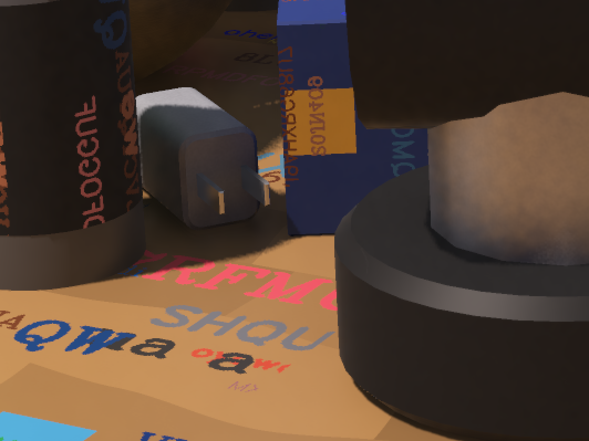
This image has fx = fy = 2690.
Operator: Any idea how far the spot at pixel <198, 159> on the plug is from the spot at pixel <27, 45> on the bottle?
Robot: 0.07 m
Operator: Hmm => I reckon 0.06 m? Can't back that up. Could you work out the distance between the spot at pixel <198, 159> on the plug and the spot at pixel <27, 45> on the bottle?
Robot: 0.07 m
